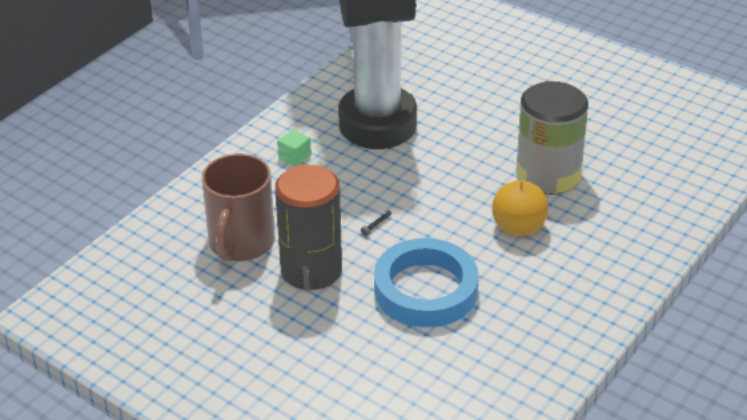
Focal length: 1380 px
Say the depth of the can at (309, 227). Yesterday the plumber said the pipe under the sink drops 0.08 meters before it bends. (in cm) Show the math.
True span ~ 13.2 cm
Edge pixels: (305, 166), (313, 289)
Span in the image = sqrt((313 - 305)**2 + (289 - 166)**2) = 123 px
Distance from the camera = focal length * true span / span in the image = 1380 * 13.2 / 123 = 148.1 cm
